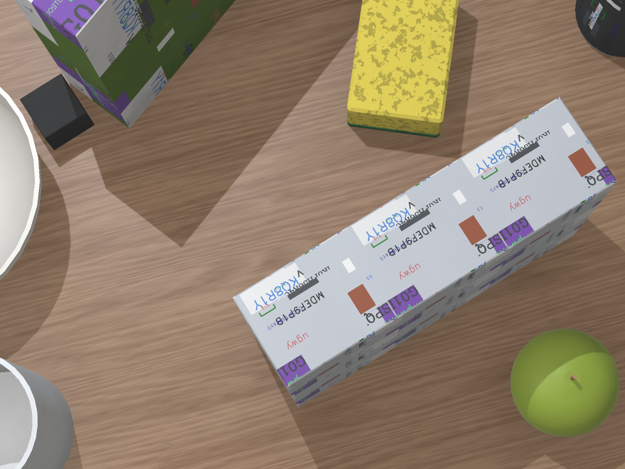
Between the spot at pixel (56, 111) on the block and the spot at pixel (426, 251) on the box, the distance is 11.5 in.
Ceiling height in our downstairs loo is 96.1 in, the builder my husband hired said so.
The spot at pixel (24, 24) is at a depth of 38.9 in.
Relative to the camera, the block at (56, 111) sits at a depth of 37.1 in.
